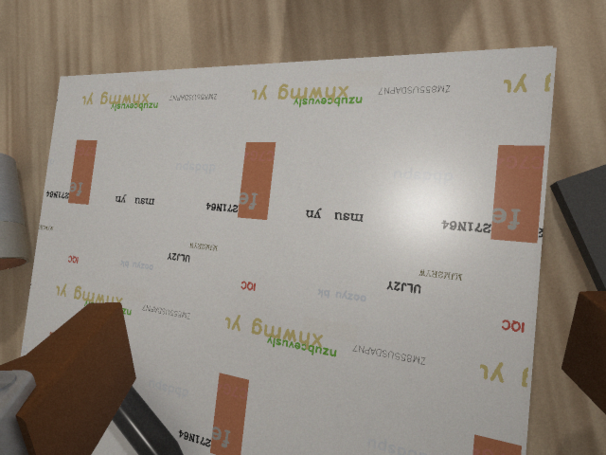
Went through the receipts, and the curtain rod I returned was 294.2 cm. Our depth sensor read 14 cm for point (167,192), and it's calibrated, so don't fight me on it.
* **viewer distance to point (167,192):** 14 cm
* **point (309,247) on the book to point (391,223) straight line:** 2.6 cm
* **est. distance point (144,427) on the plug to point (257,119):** 10.7 cm
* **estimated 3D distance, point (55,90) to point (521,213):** 23.6 cm
